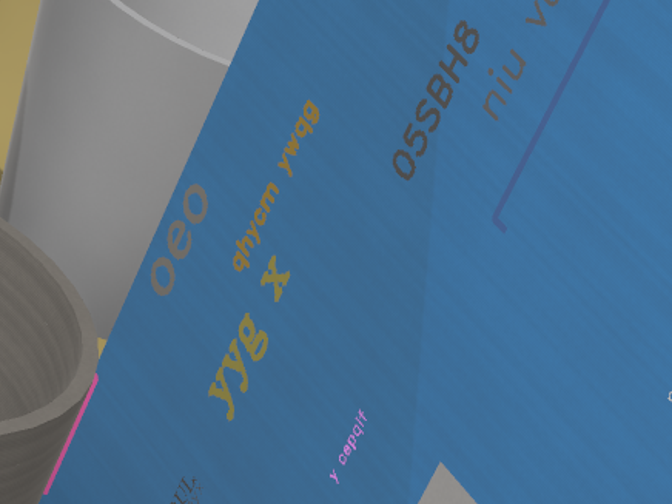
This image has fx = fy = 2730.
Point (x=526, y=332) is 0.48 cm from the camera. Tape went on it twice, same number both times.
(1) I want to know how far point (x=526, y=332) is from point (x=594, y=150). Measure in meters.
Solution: 0.035 m
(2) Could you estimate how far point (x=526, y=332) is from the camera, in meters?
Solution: About 0.476 m, going by the photo. Is 0.48 cm a typo?
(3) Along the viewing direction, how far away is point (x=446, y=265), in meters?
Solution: 0.492 m
